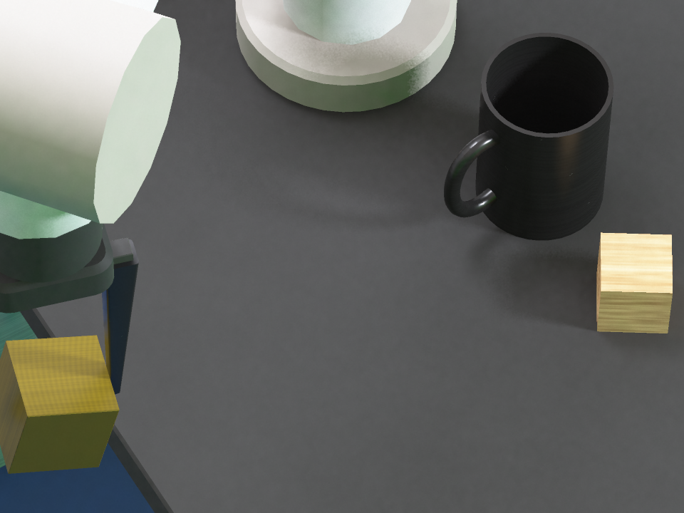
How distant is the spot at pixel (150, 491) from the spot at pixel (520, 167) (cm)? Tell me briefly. Looks like 29 centimeters.
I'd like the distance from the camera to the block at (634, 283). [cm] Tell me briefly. That's 241 centimeters.
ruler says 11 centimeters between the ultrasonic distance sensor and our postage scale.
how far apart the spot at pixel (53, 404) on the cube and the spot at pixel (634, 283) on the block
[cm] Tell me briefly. The distance is about 42 centimeters.
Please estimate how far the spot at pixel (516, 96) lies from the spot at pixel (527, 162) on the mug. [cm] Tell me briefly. Around 8 centimeters.
